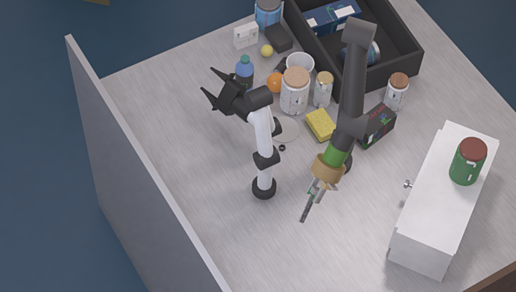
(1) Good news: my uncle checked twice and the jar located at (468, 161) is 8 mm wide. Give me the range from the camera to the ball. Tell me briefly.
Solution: 310 cm.
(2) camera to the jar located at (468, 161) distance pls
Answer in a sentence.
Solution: It's 259 cm away.
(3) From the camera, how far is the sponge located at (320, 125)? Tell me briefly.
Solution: Roughly 294 cm from the viewpoint.
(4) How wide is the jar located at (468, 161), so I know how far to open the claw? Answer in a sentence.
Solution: About 8 cm, going by the photo. Is 8 mm a typo?
